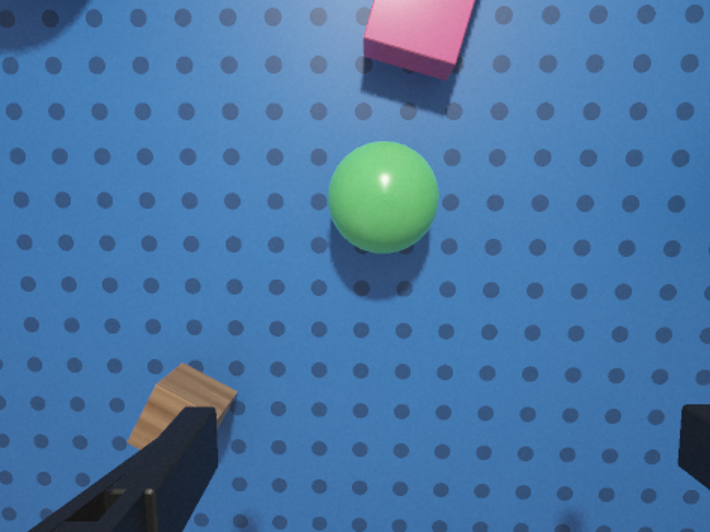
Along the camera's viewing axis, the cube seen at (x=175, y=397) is 17.8cm out.
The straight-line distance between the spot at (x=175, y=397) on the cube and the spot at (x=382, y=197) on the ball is 10.7cm.
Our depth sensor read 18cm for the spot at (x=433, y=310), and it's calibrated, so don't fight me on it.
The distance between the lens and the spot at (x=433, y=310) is 18cm.
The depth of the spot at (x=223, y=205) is 17.8cm.
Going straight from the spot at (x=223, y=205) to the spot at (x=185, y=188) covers 1.5cm.
